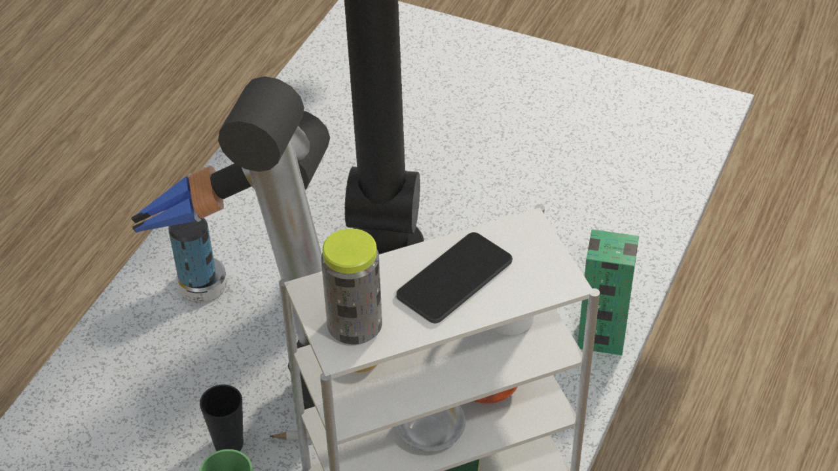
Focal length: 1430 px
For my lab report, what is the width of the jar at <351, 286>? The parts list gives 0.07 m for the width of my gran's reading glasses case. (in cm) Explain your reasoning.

Distance from the camera ~ 178.8 cm
Edge pixels: (324, 288), (380, 284)
Size in the image = sqrt((380 - 324)**2 + (288 - 284)**2) = 56 px
Physical size = distance from the camera * size in the image / focal length = 178.8 * 56 / 1430 = 7.0 cm
